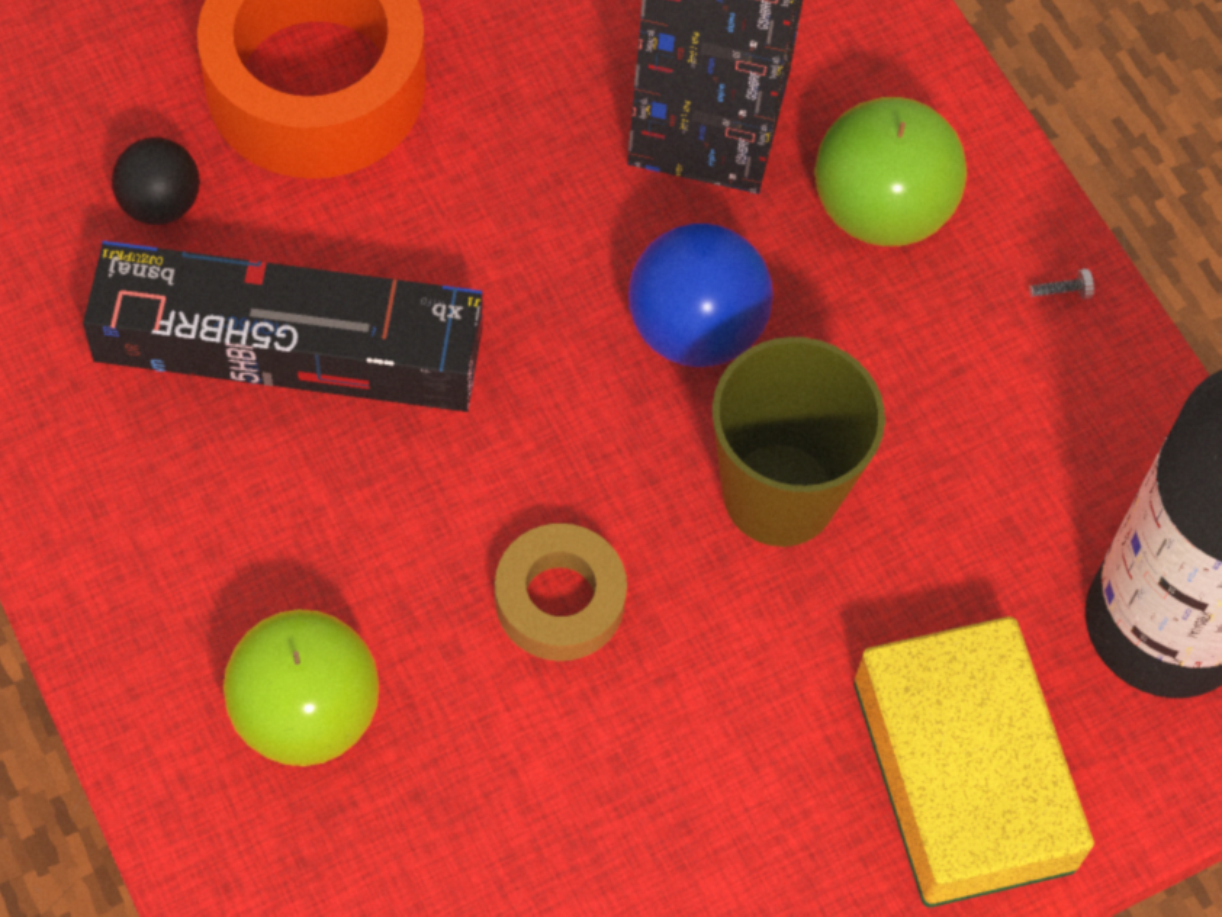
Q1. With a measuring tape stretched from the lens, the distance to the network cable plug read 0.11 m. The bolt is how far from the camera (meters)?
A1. 1.33

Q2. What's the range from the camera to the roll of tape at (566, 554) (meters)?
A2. 1.26

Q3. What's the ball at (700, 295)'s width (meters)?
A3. 0.07

